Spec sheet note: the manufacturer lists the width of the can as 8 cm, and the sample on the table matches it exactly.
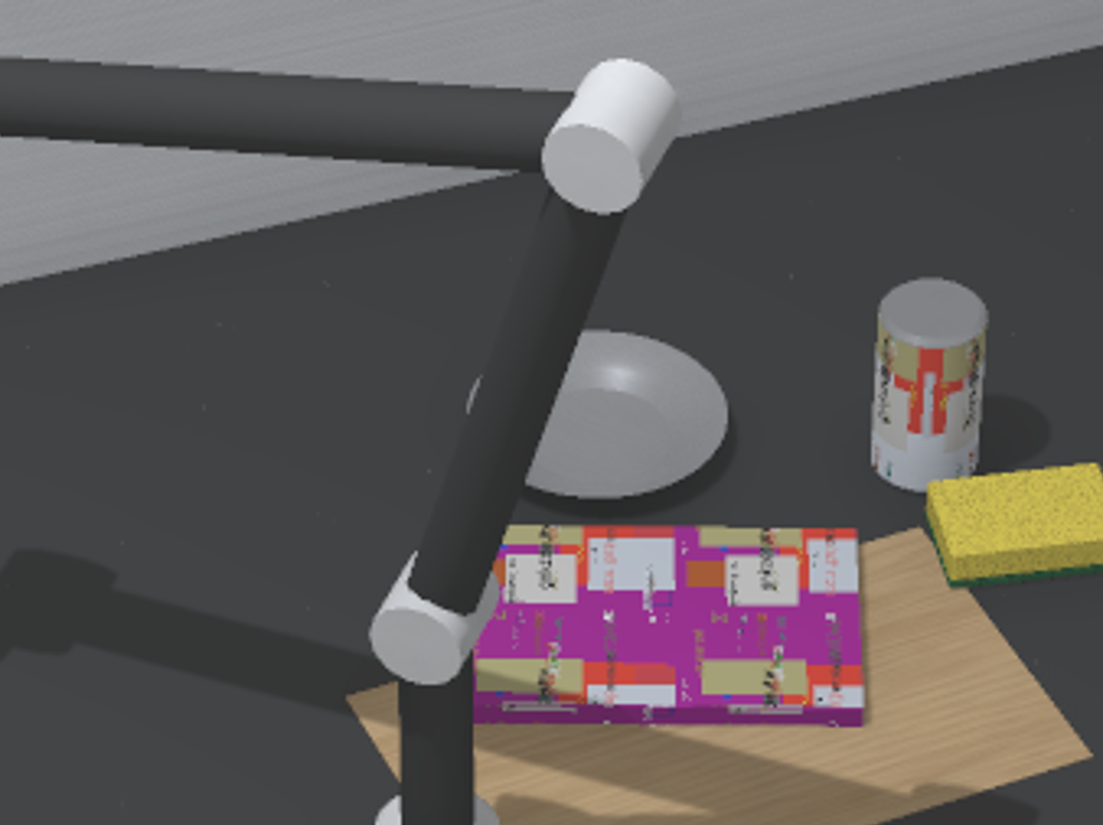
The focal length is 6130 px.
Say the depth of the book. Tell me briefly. Measured from the camera, the book is 462 cm away.
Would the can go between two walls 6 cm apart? nope
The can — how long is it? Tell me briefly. The overall length of the can works out to 16 cm.
